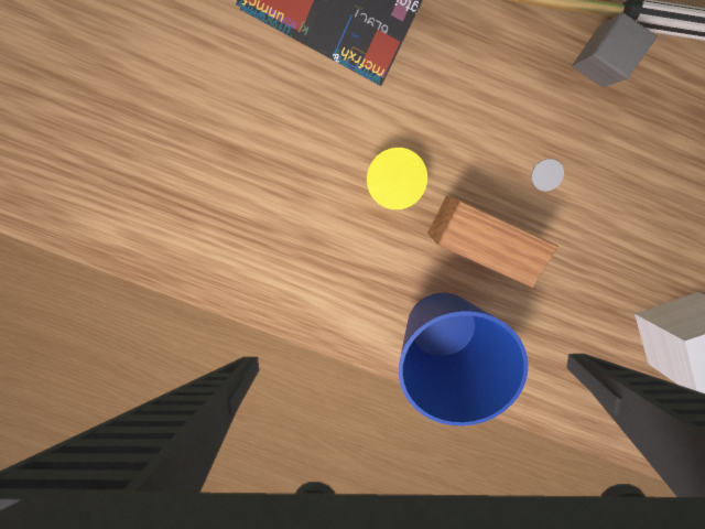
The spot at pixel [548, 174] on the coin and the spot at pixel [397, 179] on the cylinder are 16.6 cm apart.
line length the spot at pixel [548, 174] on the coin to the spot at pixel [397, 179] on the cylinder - 16.6 cm
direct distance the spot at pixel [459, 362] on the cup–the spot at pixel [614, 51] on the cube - 34.3 cm
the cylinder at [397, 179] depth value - 37.7 cm
